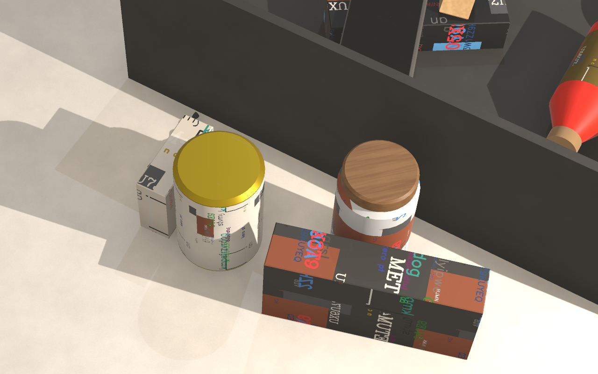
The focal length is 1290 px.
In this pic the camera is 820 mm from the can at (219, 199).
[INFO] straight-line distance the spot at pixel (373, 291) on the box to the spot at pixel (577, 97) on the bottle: 233 mm
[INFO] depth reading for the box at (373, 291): 816 mm
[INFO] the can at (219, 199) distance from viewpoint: 820 mm
